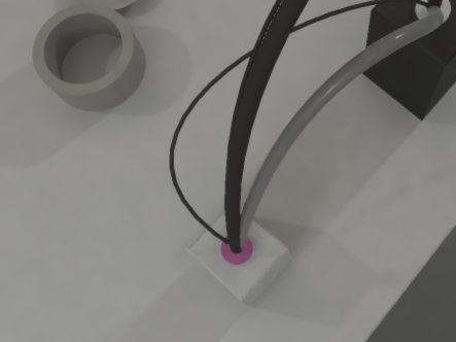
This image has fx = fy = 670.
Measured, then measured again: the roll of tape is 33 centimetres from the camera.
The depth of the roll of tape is 33 centimetres.
